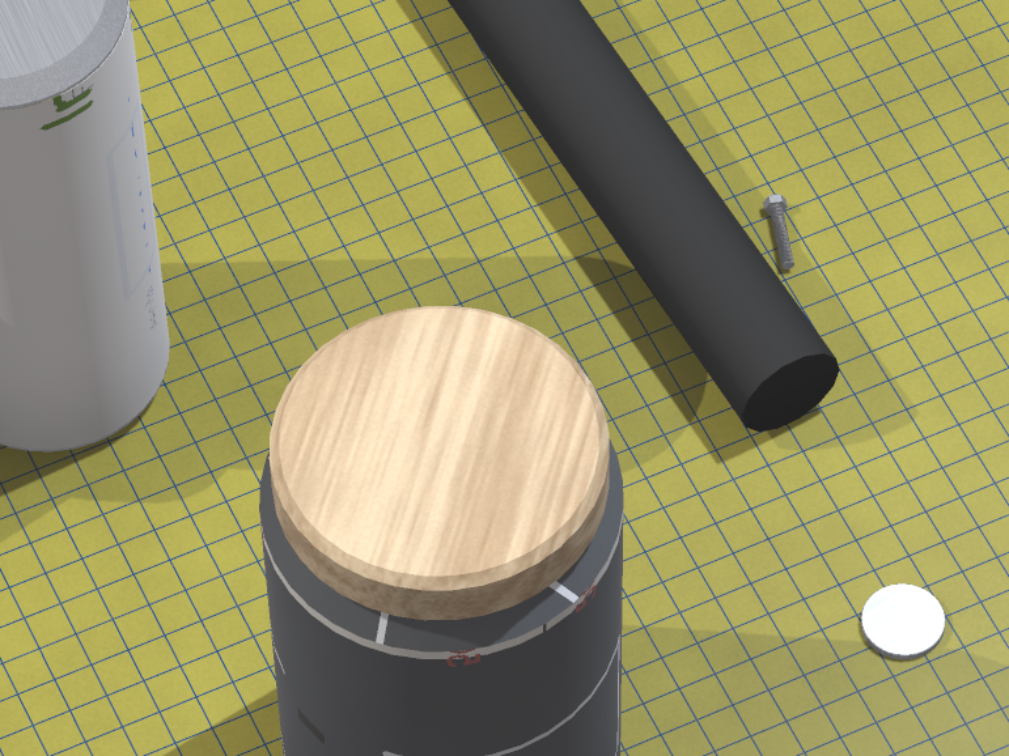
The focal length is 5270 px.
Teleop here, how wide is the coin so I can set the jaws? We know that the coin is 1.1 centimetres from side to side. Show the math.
Physical size ≈ 1.1 cm (given)
So the width is 1.1 cm.
